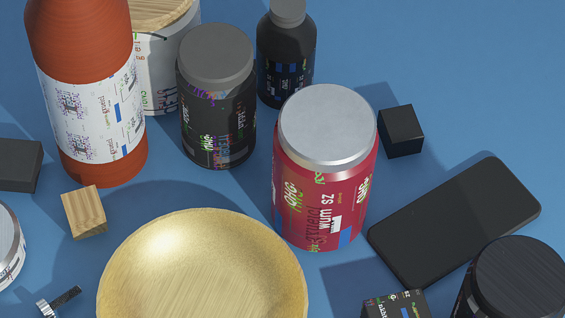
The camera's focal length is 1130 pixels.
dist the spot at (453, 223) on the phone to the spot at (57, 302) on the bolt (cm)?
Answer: Around 32.8 cm.
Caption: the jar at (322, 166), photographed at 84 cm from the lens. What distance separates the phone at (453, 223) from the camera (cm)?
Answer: Around 96.4 cm.
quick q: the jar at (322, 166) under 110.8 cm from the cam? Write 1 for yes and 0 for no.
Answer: 1
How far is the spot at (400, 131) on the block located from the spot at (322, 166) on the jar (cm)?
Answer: Around 17 cm.
